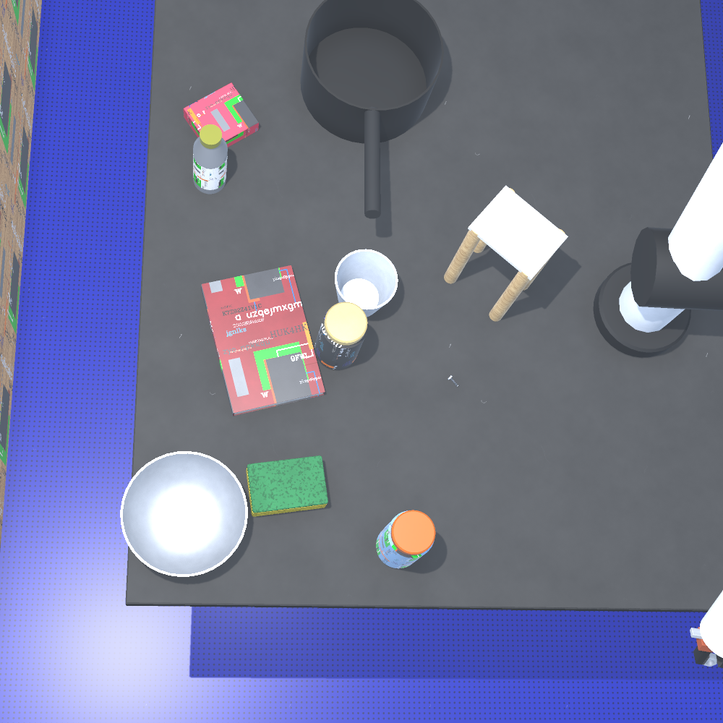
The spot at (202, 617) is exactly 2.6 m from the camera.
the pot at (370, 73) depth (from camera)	1.96 m.
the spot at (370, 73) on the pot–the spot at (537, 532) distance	0.73 m.
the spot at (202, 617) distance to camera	2.6 m.
